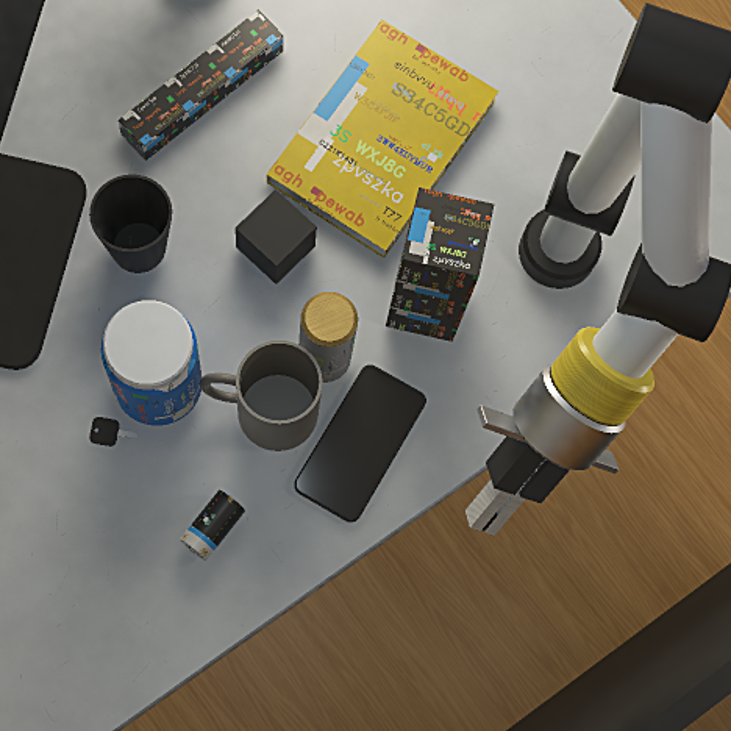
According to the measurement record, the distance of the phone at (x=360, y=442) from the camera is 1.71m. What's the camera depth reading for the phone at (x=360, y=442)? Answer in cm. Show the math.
Distance = 171.0 cm (your figure)
So the depth is 171.0 cm.
